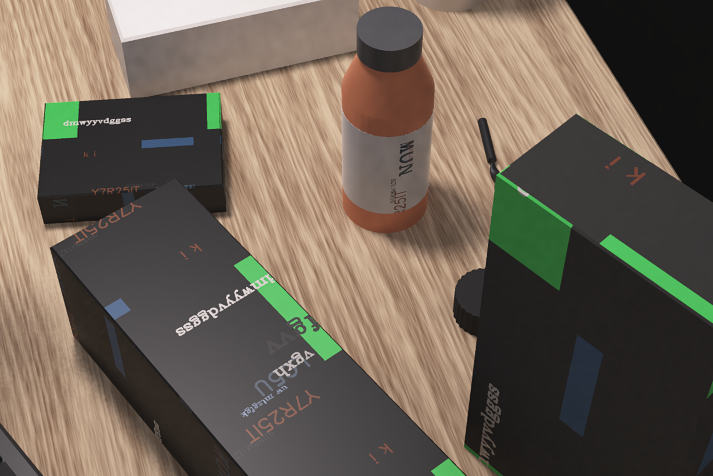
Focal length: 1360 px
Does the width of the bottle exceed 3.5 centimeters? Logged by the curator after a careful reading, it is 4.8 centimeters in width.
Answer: yes
